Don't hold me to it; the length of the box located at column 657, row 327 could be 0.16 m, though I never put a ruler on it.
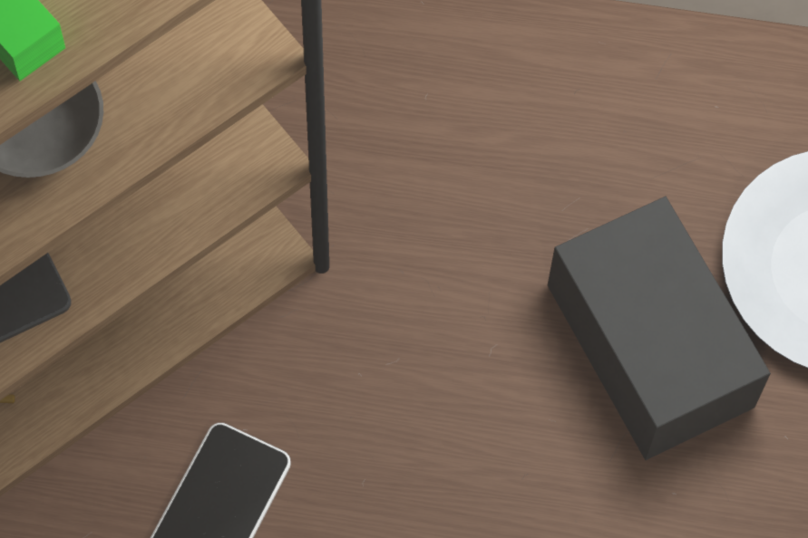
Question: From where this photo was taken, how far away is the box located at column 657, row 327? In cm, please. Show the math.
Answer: Physical size ≈ 19.9 cm
Edges: (600, 225), (713, 427)
Size in the image = √((713 - 600)² + (427 - 225)²) = 231 px
Focal length ≈ 2420 px
Depth = focal length · physical size / size in the image = 2420 · 19.9 / 231 = 208.5 cm
